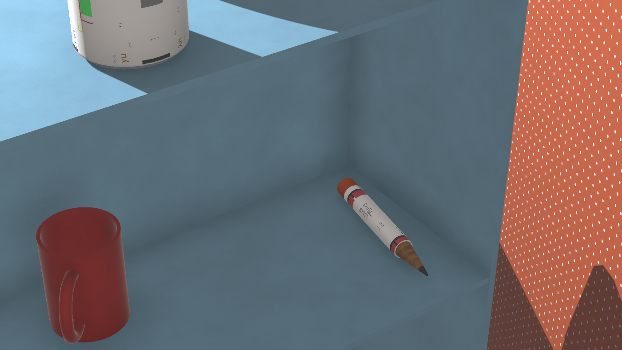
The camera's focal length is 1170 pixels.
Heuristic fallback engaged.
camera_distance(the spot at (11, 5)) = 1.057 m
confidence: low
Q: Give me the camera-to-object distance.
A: 0.802 m
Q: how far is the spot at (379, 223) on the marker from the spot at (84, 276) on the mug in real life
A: 0.277 m
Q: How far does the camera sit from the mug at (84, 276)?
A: 0.903 m
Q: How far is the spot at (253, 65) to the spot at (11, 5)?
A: 0.184 m
